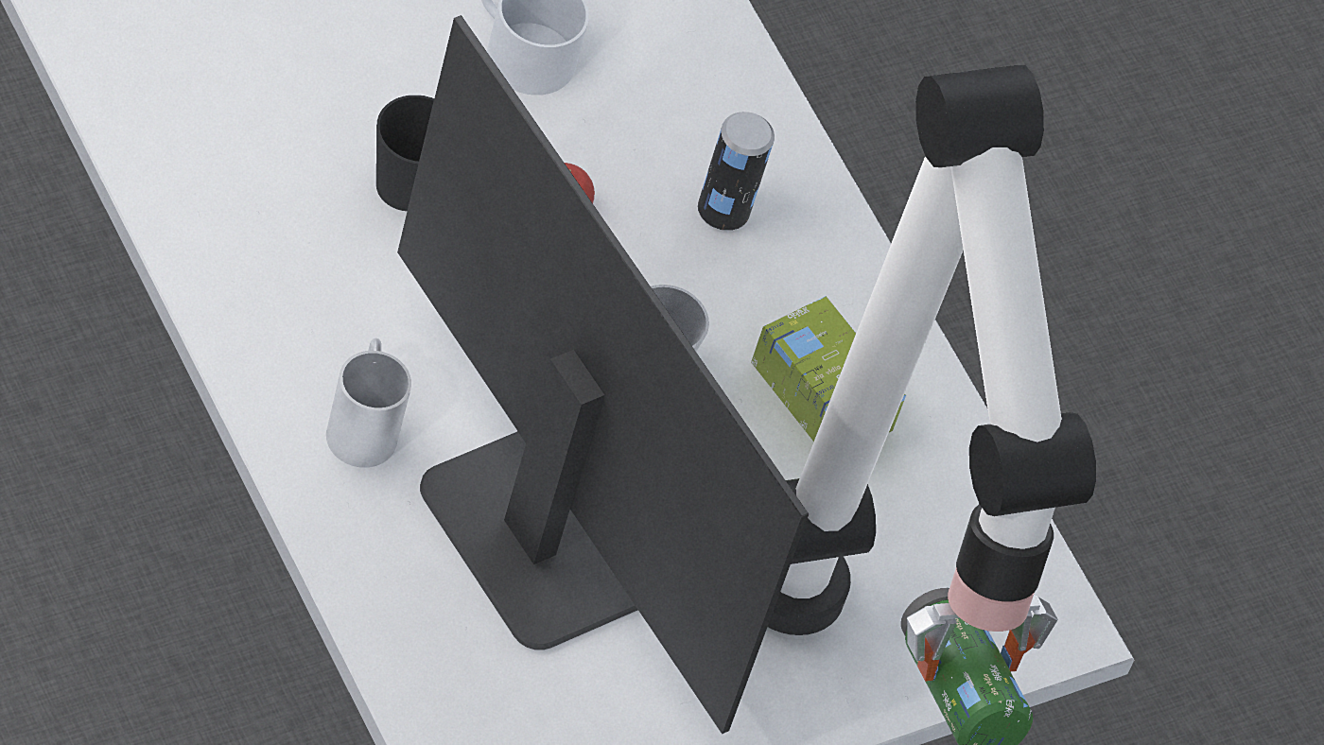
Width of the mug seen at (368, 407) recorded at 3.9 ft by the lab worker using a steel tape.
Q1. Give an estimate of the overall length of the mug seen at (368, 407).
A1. 0.4 ft

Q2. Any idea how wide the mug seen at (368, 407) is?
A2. 3.9 ft can't be right. It looks like about 0.2 ft.

